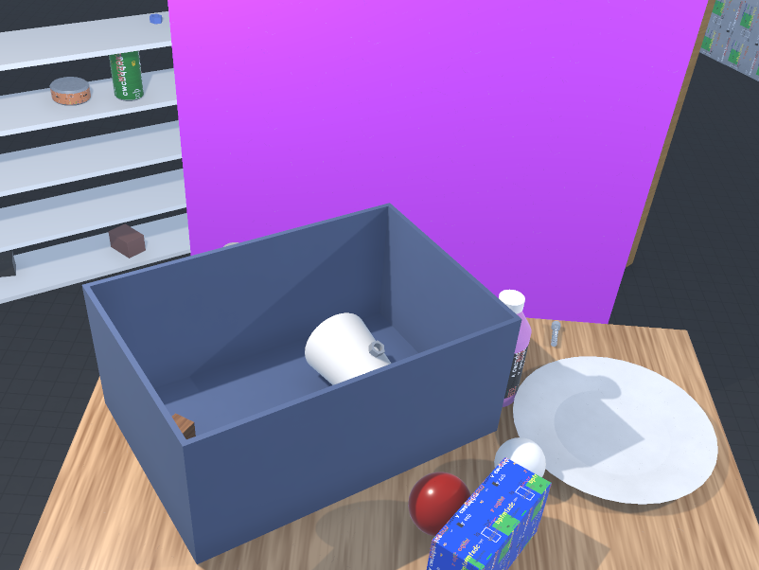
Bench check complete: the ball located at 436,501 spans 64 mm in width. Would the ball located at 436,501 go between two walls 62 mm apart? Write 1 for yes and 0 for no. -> 0
